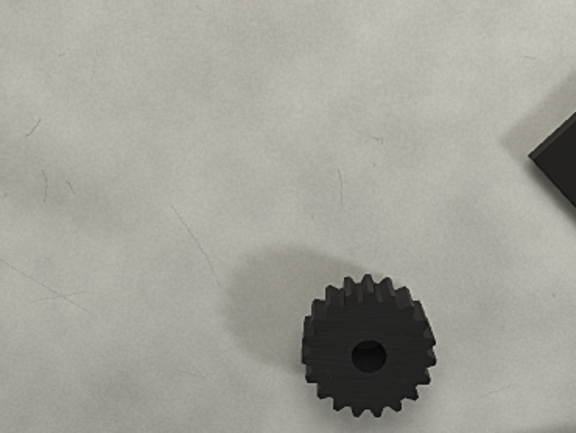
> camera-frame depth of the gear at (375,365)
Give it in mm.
216
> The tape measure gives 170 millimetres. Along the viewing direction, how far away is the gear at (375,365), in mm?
170
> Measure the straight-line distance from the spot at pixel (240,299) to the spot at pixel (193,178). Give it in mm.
32
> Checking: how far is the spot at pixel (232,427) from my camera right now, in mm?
187
